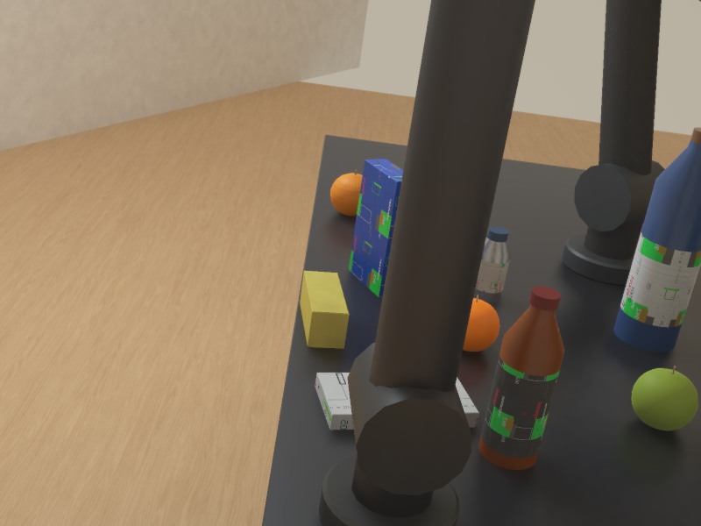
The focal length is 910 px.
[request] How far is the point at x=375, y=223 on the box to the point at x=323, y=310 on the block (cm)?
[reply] My estimate is 21.8 centimetres.
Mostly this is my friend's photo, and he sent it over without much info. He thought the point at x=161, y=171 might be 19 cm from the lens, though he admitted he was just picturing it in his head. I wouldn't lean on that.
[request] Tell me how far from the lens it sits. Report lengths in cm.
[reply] It's 378.9 centimetres away.
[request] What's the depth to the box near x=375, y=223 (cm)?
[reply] Roughly 131.3 centimetres from the viewpoint.
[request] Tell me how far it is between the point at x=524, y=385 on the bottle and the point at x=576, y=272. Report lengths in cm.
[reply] About 61.8 centimetres, straight-line.
